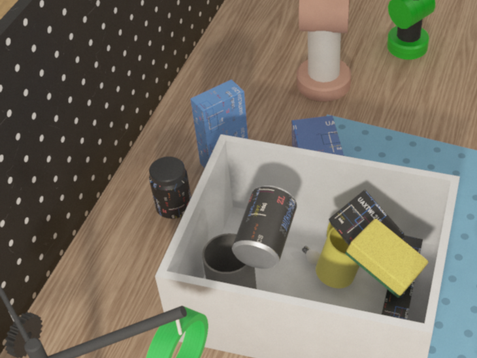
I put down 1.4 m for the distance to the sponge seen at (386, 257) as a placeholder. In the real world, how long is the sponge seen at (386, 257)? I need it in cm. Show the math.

Depth ≈ 122.1 cm
Edge pixels: (359, 234), (414, 280)
Size in the image = √((414 - 359)² + (280 - 234)²) = 72 px
Focal length ≈ 820 px
Actual size = depth · size in the image / focal length = 122.1 · 72 / 820 = 10.7 cm
